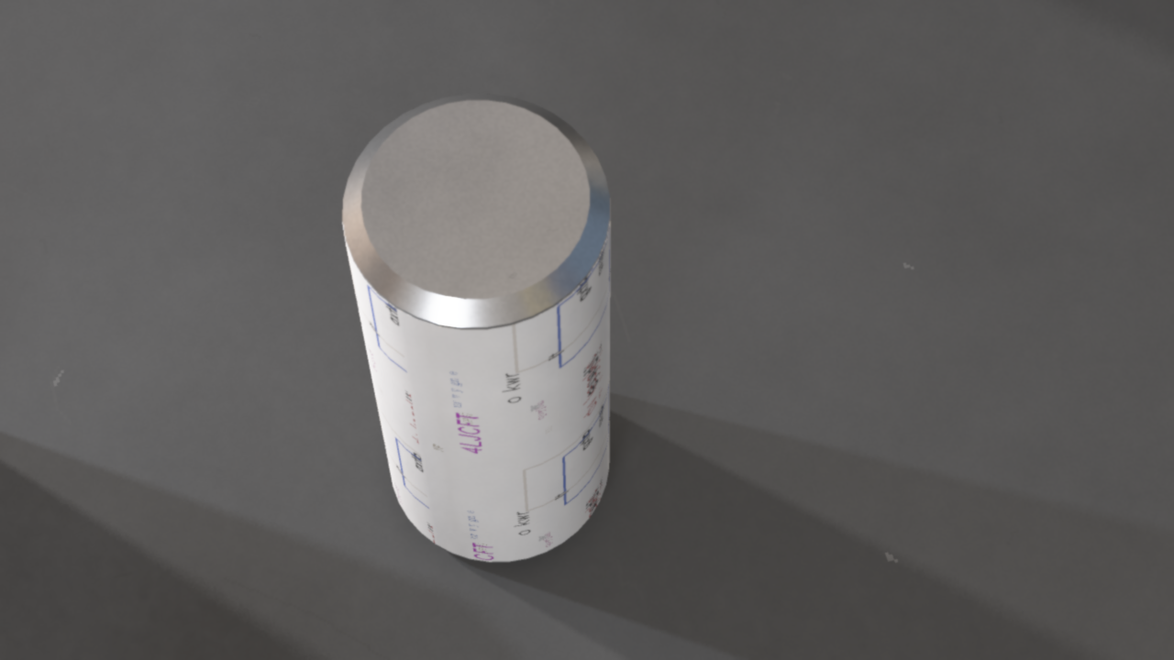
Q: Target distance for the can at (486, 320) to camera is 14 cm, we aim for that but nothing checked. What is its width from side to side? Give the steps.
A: Distance: about 51.4 cm
Edge pixels: (362, 328), (609, 328)
Size in the image = 609 - 362 = 247 px
Focal length: about 2490 px
Physical size = distance * size in the image / focal length = 51.4 * 247 / 2490 = 5.1 cm
